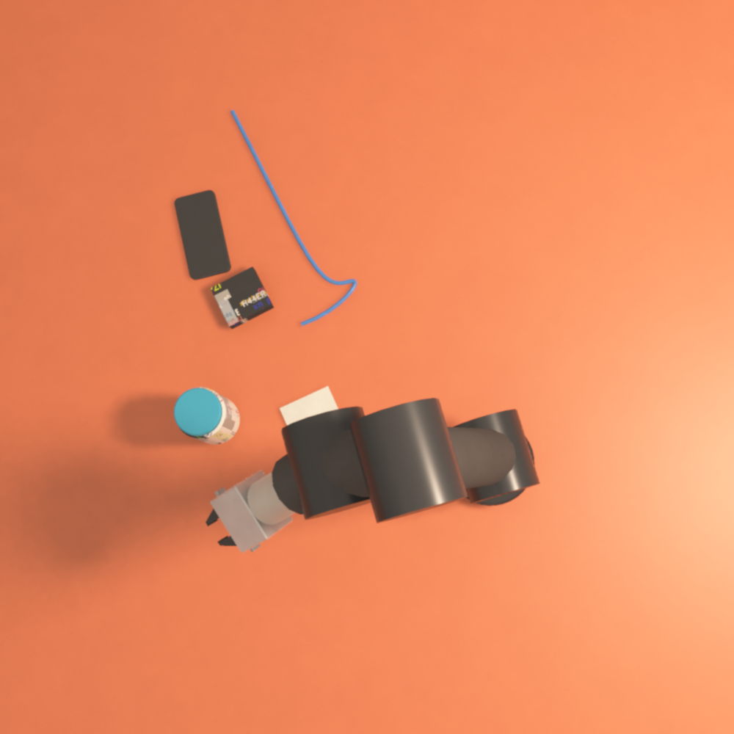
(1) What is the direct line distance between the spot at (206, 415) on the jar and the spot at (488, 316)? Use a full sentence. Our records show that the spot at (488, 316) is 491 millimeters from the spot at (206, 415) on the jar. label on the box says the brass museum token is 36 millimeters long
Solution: The spot at (206, 415) on the jar and the spot at (488, 316) are 491 millimeters apart.
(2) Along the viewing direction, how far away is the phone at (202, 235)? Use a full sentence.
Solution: The range from the camera to the phone at (202, 235) is 1781 millimeters.
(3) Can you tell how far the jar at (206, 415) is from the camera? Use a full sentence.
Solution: Along the camera's viewing axis, the jar at (206, 415) is 1601 millimeters out.
